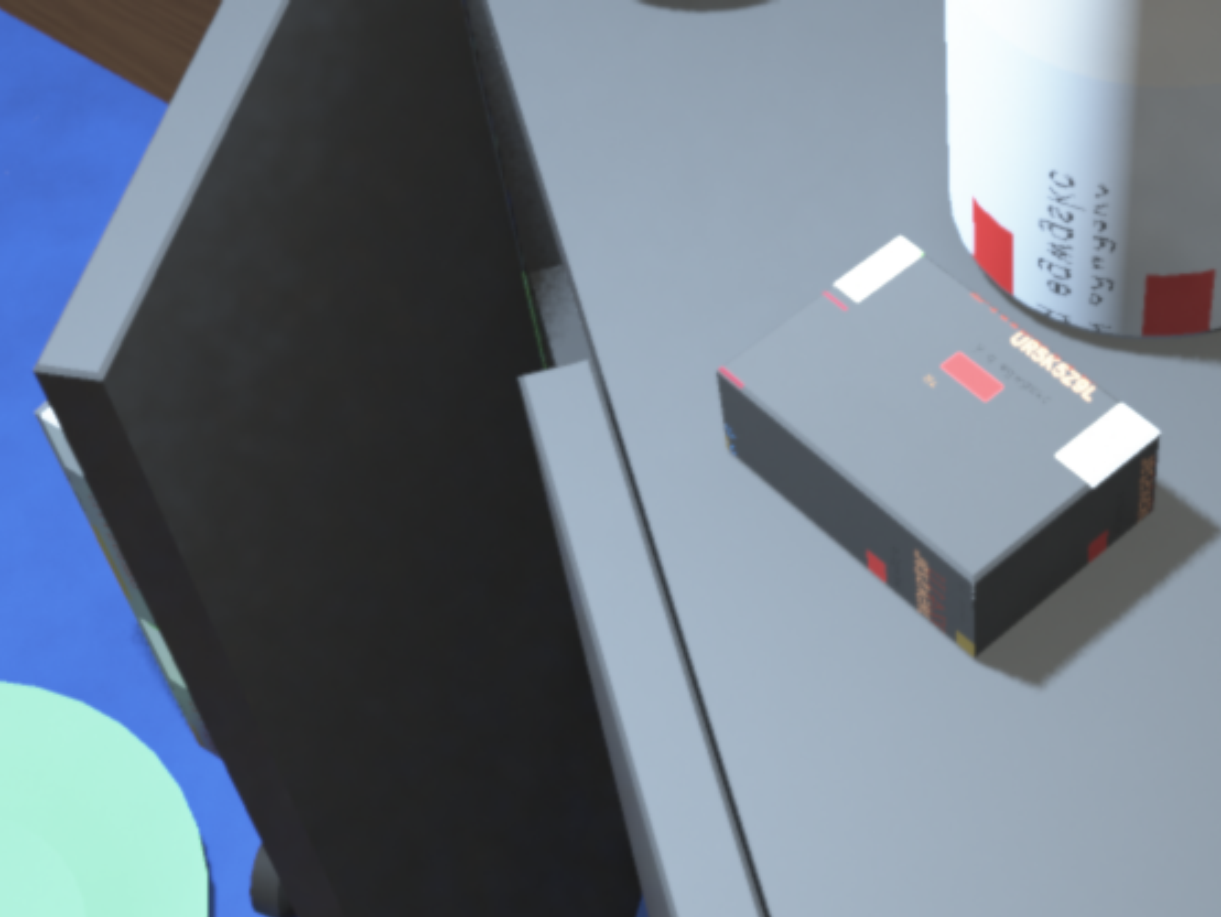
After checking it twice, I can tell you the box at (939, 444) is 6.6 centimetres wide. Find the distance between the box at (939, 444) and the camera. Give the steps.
Real size ≈ 6.6 cm, as given
Edges: (794, 314), (1087, 562)
Apparent size = √((1087 - 794)² + (562 - 314)²) = 384 px
Focal length ≈ 2510 px
Depth = focal length × real size / apparent size = 2510 × 6.6 / 384 = 43.1 cm
